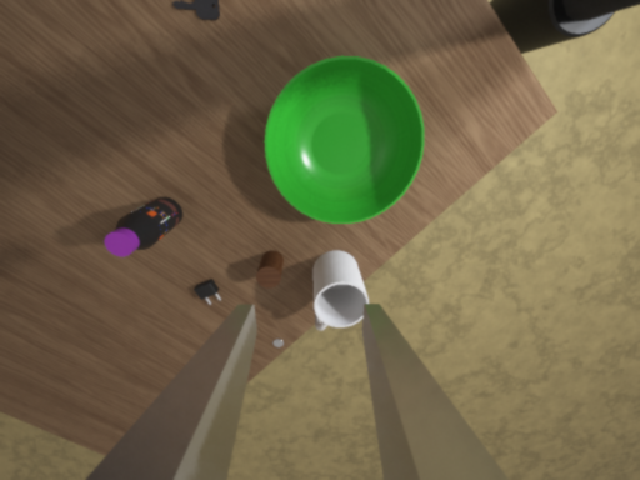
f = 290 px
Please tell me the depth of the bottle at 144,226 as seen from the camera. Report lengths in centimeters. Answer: about 34.3 cm
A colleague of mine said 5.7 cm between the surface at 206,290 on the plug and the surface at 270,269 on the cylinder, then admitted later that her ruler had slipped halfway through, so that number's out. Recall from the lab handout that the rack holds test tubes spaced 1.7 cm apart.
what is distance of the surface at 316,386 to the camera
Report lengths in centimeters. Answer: about 146.6 cm
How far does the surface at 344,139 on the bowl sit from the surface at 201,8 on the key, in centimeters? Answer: about 22.3 cm
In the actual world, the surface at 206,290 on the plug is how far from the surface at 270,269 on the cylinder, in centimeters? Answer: about 13.2 cm
